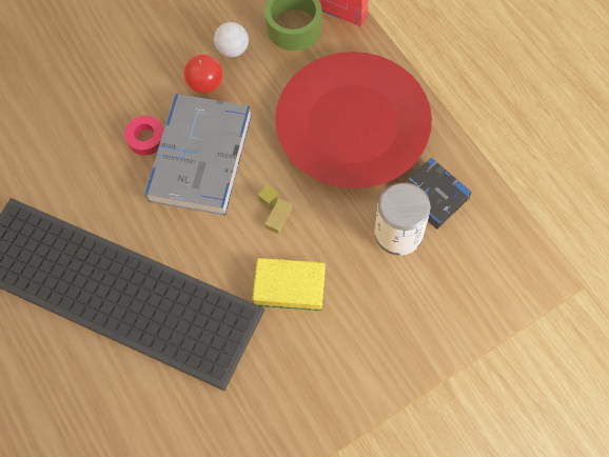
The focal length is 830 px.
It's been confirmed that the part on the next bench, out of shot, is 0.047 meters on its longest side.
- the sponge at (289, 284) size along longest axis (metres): 0.1
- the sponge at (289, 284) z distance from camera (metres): 1.2
